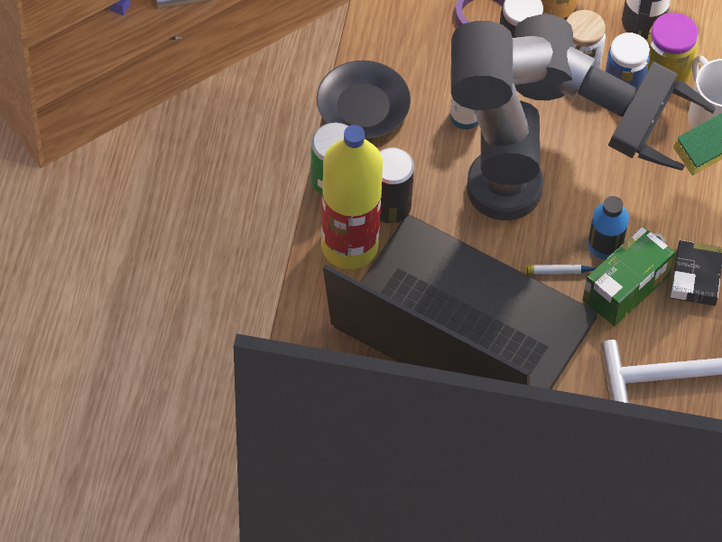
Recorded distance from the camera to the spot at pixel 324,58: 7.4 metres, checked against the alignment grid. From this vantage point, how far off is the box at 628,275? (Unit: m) 5.49 metres
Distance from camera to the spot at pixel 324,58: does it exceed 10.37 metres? no
